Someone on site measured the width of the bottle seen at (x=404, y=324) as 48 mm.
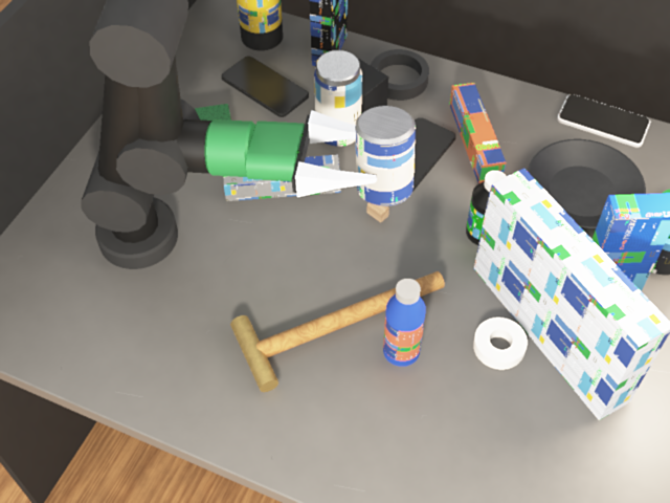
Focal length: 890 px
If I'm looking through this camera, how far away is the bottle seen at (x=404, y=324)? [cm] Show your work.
True span ~ 4.8 cm (given)
Edges: (385, 320), (423, 324)
Apparent span = sqrt((423 - 385)**2 + (324 - 320)**2) = 38 px
Depth = focal length * true span / apparent span = 890 * 4.8 / 38 = 112.4 cm
